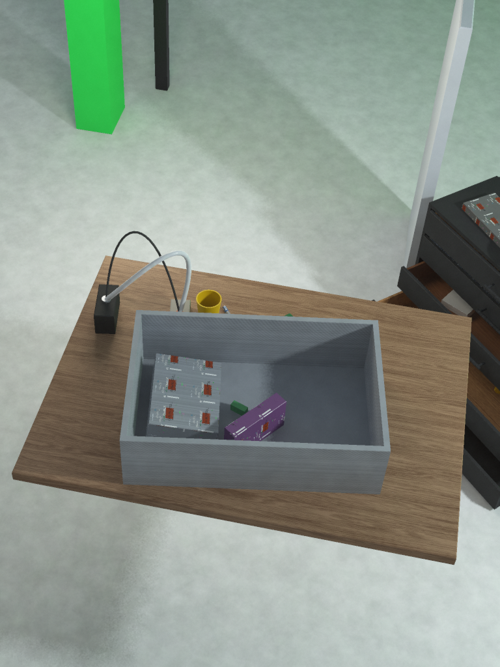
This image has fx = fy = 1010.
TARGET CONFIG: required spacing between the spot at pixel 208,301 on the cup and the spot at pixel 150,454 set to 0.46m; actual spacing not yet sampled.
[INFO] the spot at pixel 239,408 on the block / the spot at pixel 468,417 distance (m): 1.06
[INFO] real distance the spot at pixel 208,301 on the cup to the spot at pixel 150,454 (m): 0.57
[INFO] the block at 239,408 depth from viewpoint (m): 2.49
